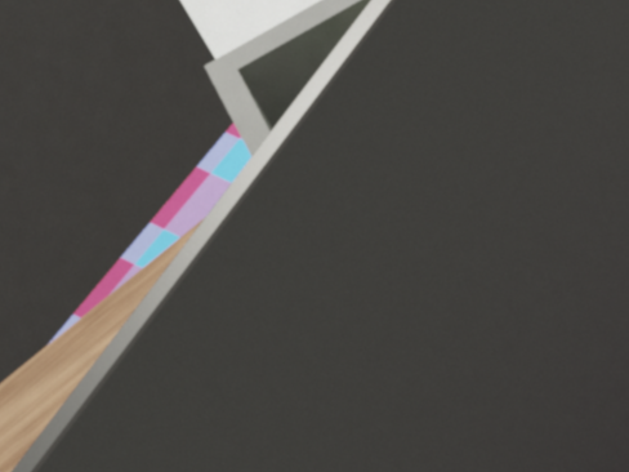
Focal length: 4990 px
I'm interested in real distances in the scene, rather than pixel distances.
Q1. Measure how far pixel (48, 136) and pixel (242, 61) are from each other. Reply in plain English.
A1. approx 0.62 m

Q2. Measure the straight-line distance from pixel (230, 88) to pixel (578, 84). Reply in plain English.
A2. About 0.35 m apart.

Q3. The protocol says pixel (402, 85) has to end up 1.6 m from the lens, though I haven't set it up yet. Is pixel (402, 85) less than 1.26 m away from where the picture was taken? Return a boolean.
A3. false

